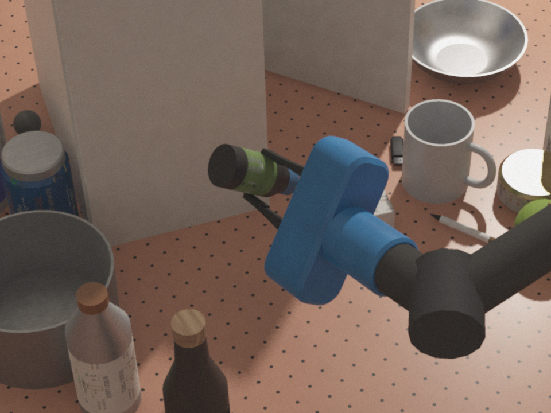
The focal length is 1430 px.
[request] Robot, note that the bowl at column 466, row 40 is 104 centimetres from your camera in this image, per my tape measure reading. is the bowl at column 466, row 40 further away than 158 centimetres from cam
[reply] No.
